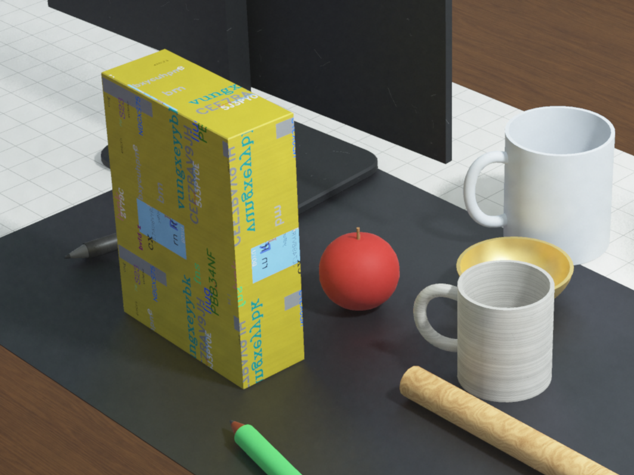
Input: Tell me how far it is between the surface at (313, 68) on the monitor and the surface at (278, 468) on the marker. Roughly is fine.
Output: 0.4m.
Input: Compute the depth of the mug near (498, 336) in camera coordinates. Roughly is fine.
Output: 1.5m.
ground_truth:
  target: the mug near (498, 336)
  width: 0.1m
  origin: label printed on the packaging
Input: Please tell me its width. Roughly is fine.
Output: 0.1m.
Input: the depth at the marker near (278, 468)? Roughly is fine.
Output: 1.3m.
